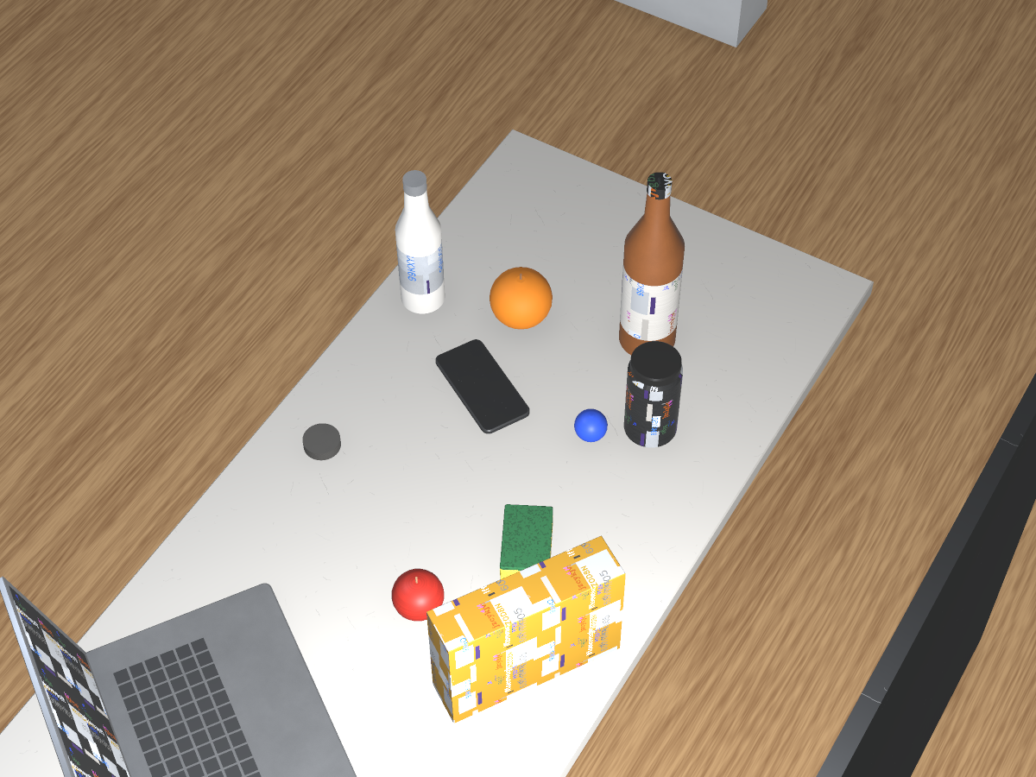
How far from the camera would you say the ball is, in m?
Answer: 2.32
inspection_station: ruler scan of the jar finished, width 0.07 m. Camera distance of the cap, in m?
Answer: 2.47
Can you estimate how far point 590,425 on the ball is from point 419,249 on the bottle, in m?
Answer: 0.34
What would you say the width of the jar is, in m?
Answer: 0.07
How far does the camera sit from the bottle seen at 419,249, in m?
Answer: 2.52
